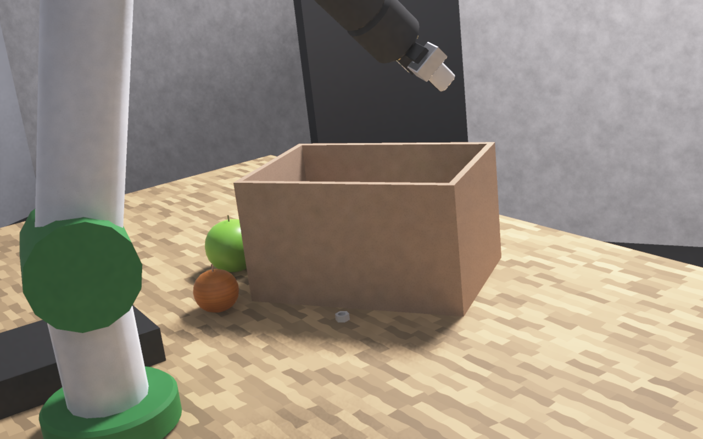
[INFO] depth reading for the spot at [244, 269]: 1.316 meters
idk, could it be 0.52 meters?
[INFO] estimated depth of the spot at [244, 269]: 1.316 meters
